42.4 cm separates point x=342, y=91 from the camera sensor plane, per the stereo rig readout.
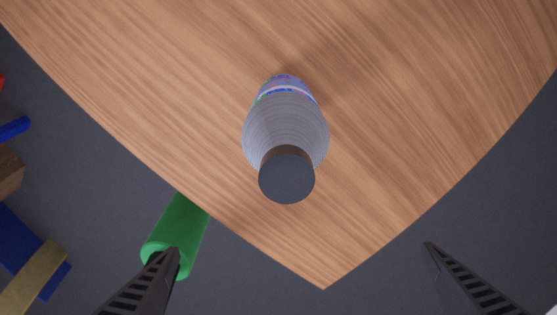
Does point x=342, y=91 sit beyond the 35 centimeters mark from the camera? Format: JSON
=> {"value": true}
